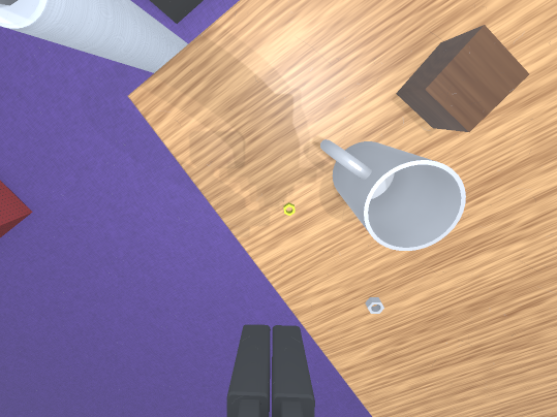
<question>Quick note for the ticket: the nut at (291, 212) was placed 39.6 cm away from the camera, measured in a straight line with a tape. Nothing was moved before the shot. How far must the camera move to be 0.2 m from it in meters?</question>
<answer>0.196 m</answer>
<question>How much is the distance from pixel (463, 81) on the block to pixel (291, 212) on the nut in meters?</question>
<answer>About 0.247 m</answer>
